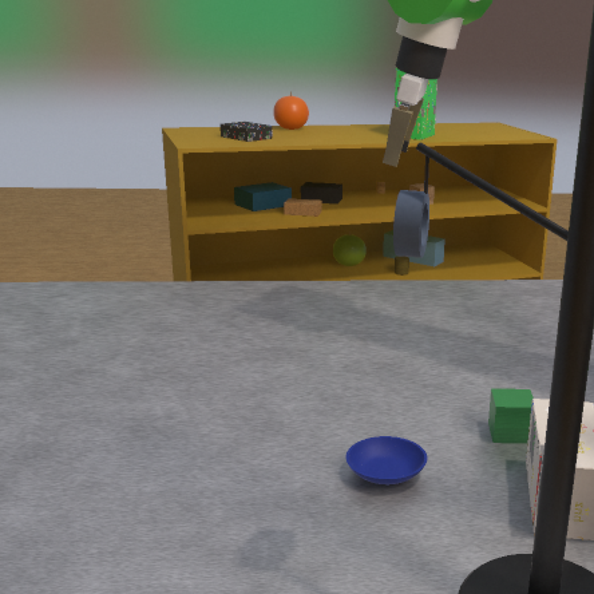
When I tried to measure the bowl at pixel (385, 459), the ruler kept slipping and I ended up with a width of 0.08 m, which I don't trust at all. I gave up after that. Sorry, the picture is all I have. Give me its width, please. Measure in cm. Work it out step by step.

Distance from the camera ≈ 80.0 cm
Opposite edges: (347, 460), (426, 460)
Apparent size = 426 - 347 = 79 px
Focal length ≈ 790 px
Real size = distance from the camera · apparent size / focal length = 80.0 · 79 / 790 = 8.0 cm
